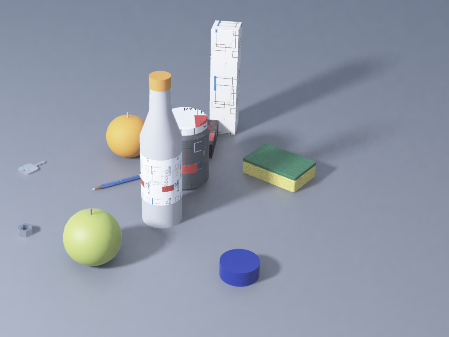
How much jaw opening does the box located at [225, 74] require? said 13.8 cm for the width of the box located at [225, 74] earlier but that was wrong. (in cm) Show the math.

Distance from the camera ~ 142.6 cm
Edge pixels: (210, 77), (239, 78)
Apparent size = sqrt((239 - 210)**2 + (78 - 77)**2) = 29 px
Focal length ~ 840 px
Real size = distance from the camera * apparent size / focal length = 142.6 * 29 / 840 = 4.9 cm
